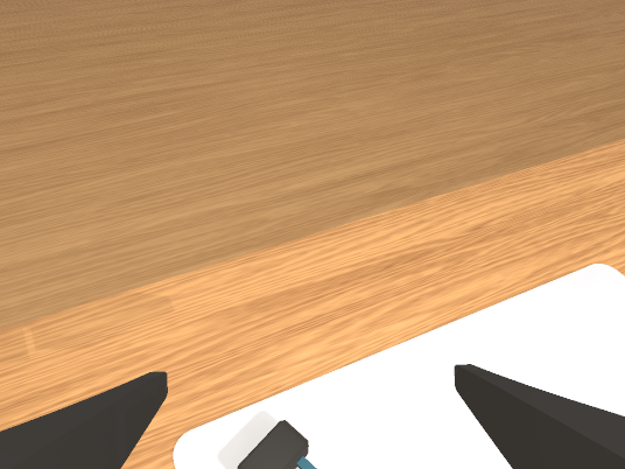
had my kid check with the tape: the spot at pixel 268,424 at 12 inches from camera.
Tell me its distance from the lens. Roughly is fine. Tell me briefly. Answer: The camera is 12 inches from the spot at pixel 268,424.
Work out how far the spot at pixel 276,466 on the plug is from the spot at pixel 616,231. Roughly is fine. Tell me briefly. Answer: I get 16 inches.
